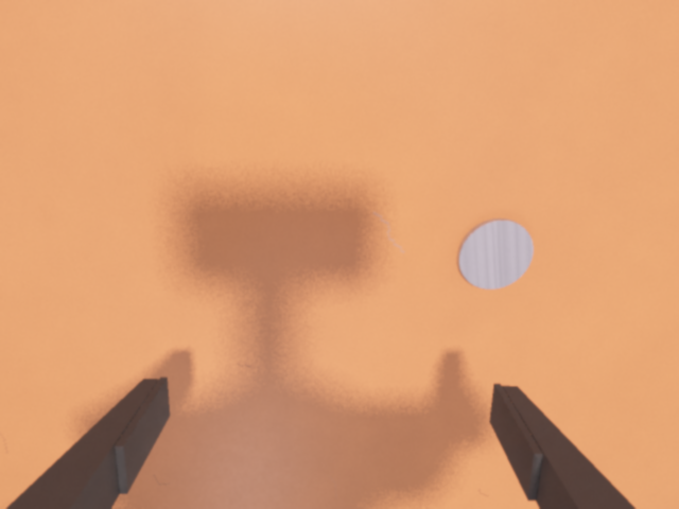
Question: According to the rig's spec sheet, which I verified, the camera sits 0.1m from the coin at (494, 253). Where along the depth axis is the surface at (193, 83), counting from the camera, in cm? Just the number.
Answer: 8.4

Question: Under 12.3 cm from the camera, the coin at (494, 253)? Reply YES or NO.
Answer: YES

